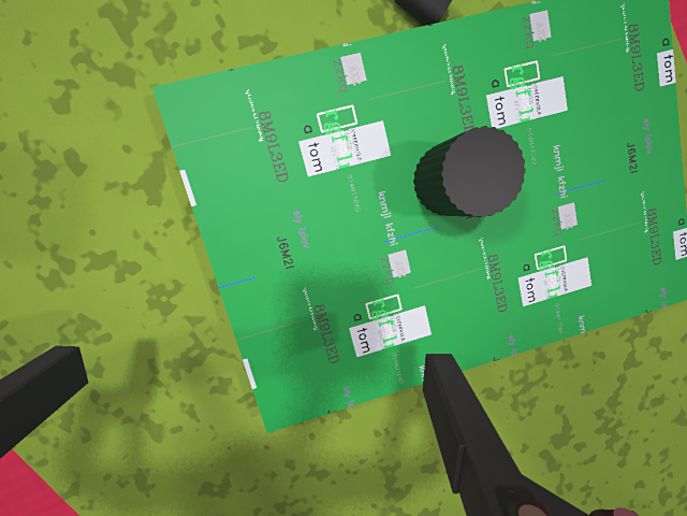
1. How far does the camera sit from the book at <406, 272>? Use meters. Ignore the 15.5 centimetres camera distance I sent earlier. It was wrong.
Around 0.15 meters.
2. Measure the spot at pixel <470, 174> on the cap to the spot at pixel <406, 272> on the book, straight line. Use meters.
The distance is about 0.051 meters.
